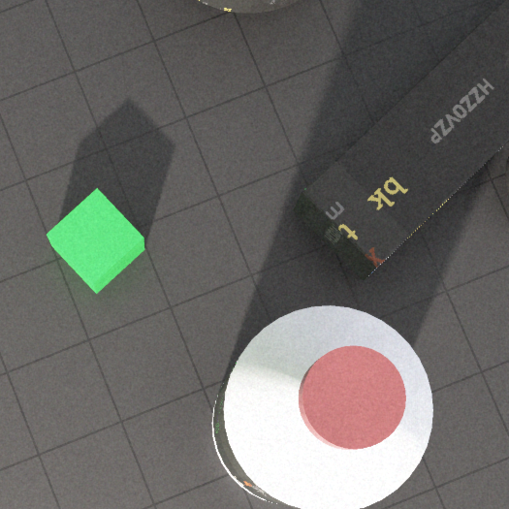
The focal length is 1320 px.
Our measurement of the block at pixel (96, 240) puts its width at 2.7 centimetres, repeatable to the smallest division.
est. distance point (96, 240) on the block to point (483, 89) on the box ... 15.3 centimetres.
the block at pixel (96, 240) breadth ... 2.7 centimetres.
